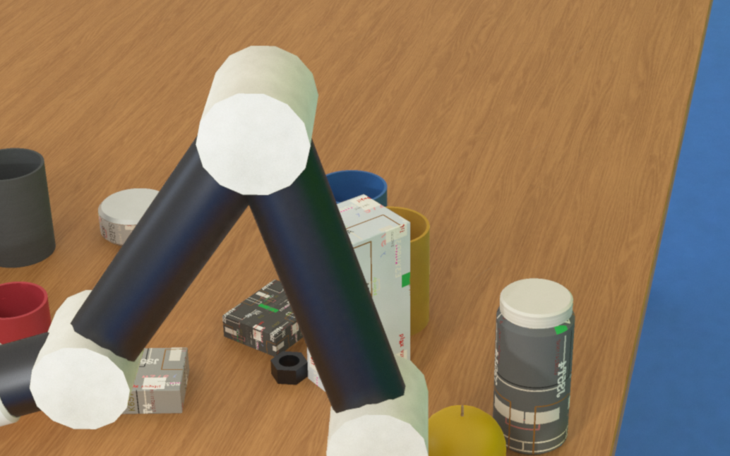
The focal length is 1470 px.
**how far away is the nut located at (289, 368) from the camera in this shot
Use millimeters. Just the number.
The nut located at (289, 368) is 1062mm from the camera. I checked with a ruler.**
1062

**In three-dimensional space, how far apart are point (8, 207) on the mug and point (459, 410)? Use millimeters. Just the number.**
447

